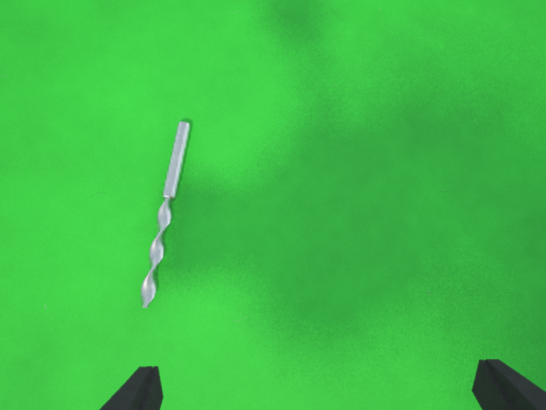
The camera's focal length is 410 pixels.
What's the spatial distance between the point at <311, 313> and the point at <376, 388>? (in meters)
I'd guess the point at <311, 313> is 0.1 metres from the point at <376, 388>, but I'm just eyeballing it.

0.039 metres

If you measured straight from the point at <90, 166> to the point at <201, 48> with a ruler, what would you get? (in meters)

0.082 metres

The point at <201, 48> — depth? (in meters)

0.211 metres

